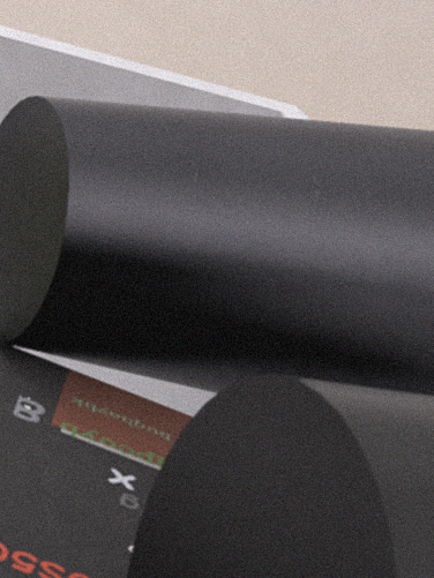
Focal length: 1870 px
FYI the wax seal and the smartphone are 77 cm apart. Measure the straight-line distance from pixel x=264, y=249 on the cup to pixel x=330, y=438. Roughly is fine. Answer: 14 cm.
